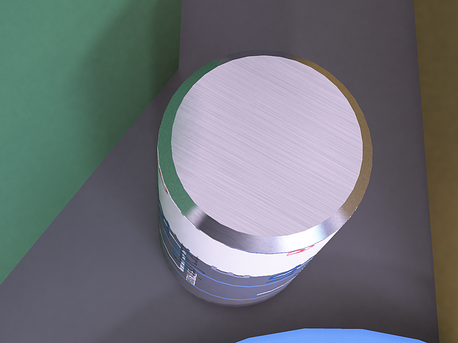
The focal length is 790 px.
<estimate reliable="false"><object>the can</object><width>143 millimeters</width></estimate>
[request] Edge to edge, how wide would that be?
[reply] About 64 millimeters.
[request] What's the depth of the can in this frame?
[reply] Approximately 233 millimeters.
